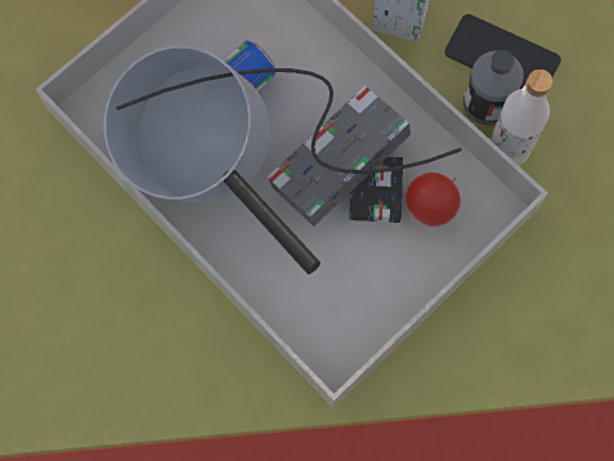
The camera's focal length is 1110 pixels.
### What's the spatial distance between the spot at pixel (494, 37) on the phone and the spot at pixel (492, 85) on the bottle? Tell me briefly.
Estimated: 16 cm.

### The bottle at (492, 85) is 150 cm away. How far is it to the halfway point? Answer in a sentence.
That would be 75 cm.

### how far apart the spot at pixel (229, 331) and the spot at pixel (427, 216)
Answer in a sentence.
I get 31 cm.

